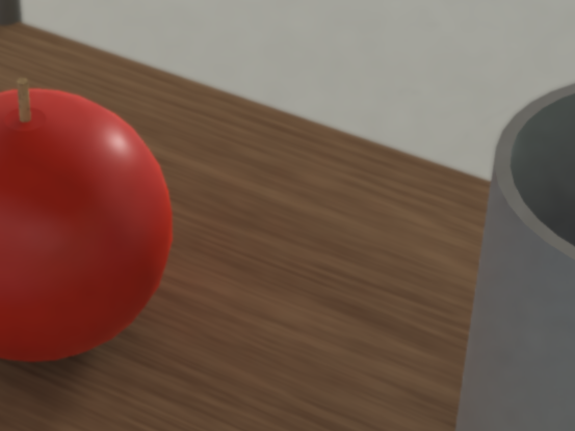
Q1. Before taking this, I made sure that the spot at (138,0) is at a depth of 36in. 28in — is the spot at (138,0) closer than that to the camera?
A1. nope

